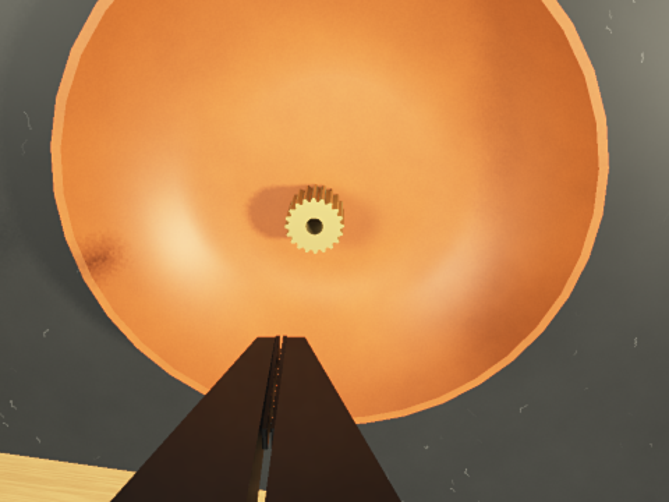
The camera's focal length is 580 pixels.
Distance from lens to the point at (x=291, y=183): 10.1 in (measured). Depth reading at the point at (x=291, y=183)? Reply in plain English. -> The distance from the camera to the point at (x=291, y=183) is 10.1 in.
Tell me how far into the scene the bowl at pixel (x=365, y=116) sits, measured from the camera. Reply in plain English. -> Relative to the camera, the bowl at pixel (x=365, y=116) sits at a depth of 9.6 in.
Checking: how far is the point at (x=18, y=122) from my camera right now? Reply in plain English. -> The z-distance from the camera to the point at (x=18, y=122) is 10 in.
